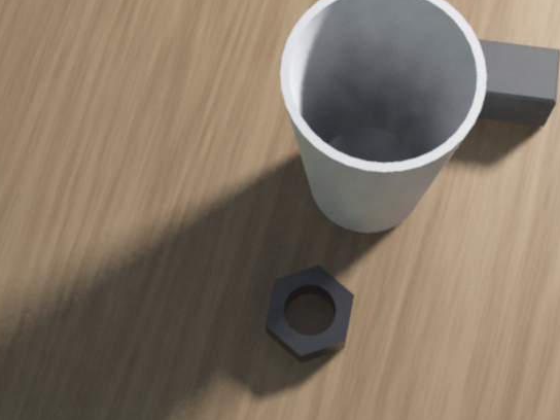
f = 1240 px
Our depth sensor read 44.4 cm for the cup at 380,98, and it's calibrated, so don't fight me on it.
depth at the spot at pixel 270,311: 43.5 cm
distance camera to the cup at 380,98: 44.4 cm
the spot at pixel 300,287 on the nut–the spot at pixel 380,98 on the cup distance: 7.3 cm
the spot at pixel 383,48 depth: 41.1 cm
